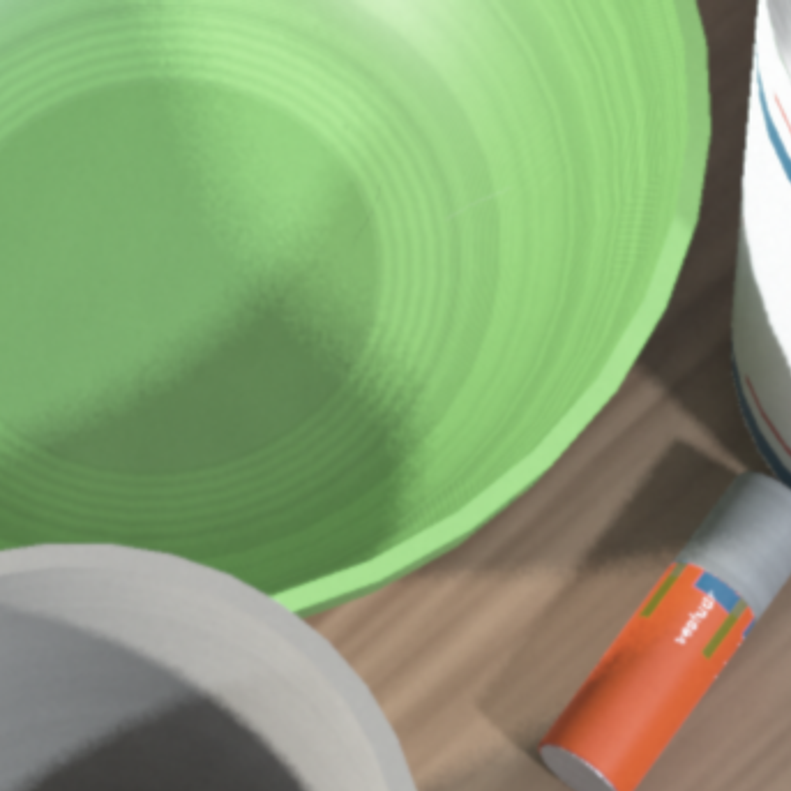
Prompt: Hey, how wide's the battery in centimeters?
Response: 1.4

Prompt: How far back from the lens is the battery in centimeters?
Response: 56.9

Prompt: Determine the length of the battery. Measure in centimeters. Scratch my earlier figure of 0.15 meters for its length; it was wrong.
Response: 5.1

